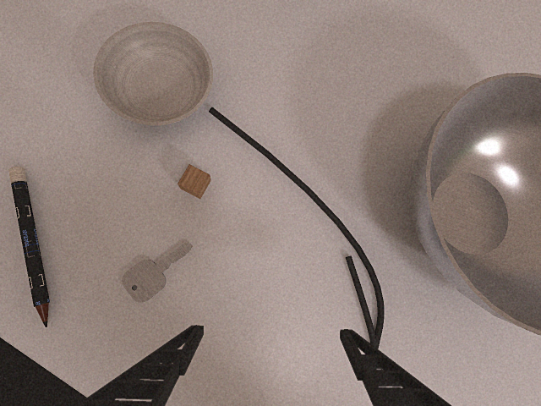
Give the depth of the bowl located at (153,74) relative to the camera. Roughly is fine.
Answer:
27 centimetres
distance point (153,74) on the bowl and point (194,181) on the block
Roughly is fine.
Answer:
11 centimetres
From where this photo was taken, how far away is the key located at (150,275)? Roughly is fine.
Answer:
24 centimetres
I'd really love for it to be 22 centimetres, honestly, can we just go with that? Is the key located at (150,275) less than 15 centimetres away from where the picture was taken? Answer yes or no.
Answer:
no
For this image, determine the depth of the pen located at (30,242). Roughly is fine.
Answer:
23 centimetres
